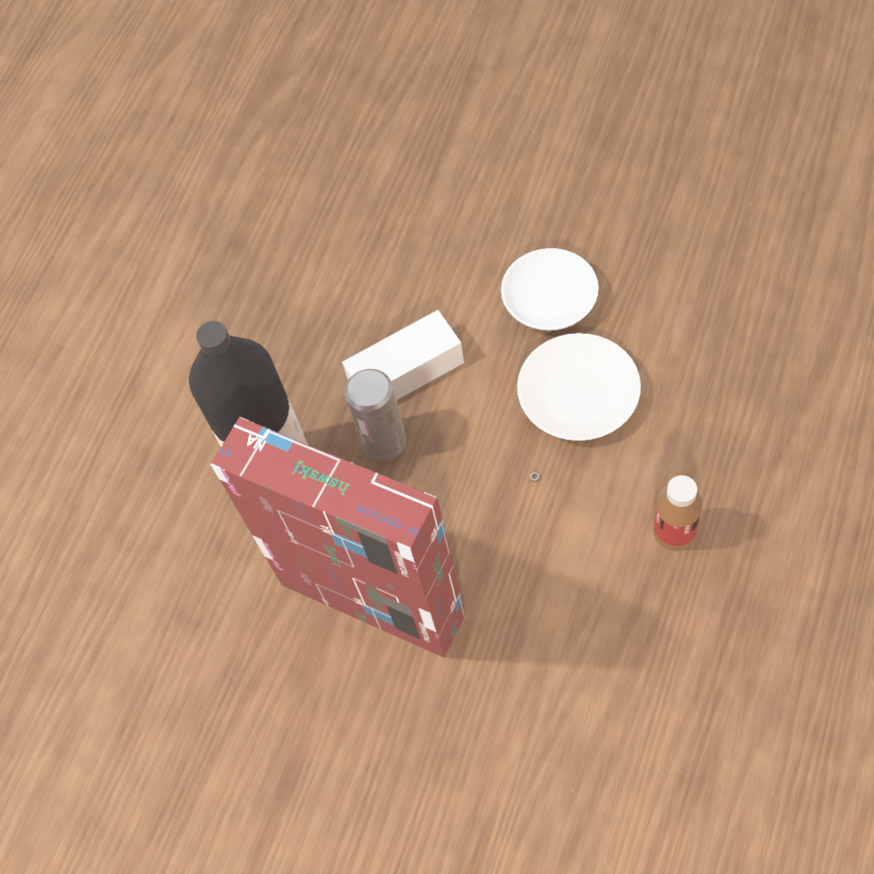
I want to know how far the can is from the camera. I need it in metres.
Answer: 1.38 m
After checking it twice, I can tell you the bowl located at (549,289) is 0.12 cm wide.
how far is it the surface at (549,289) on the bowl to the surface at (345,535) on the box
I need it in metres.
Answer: 0.55 m
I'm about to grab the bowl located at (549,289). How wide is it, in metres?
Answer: About 0.12 m, going by the photo. Is 0.12 cm a typo?
